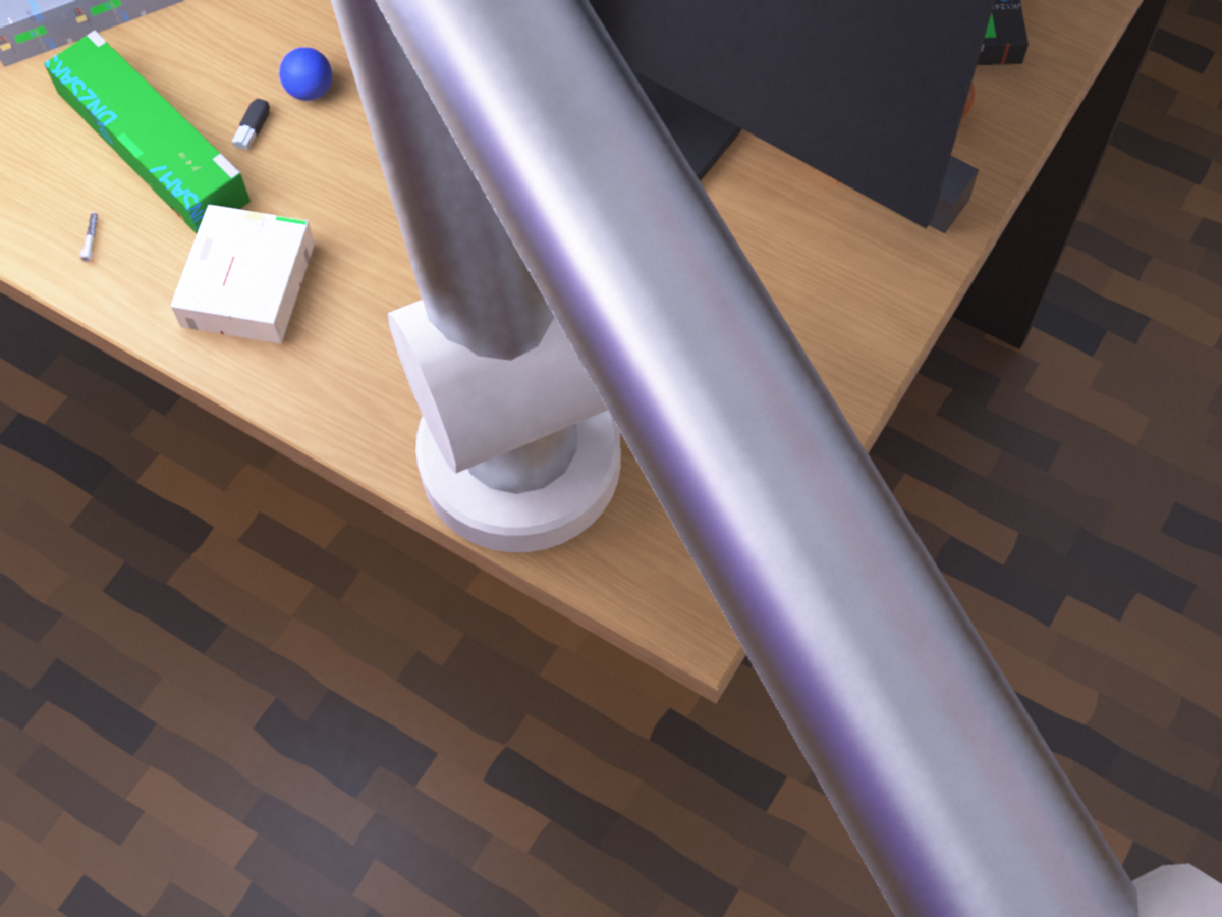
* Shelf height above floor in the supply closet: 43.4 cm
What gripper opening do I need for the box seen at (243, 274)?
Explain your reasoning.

Depth ≈ 115.6 cm
Opposite edges: (190, 255), (298, 291)
Size in pixels = √((298 - 190)² + (291 - 255)²) = 114 px
Focal length ≈ 1640 px
Actual size = depth × size in pixels / focal length = 115.6 × 114 / 1640 = 8.0 cm
